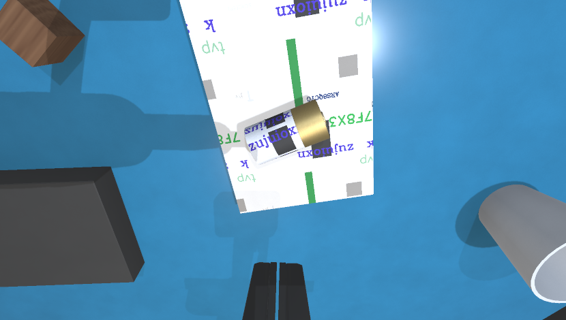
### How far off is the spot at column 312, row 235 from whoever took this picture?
313 mm

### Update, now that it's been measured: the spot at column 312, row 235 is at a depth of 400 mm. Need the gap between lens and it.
400 mm

